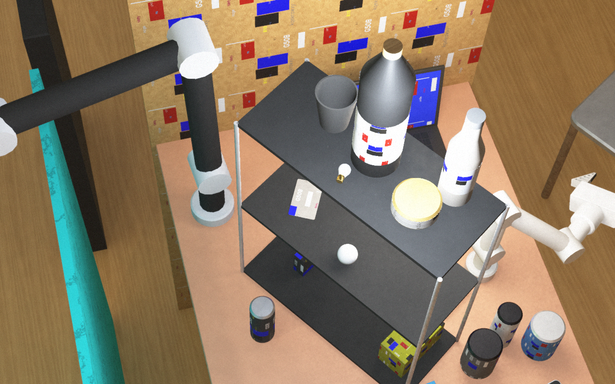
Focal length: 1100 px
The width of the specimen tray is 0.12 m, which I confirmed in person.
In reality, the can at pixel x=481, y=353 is 0.07 m wide.
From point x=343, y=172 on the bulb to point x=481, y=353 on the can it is 0.6 m.
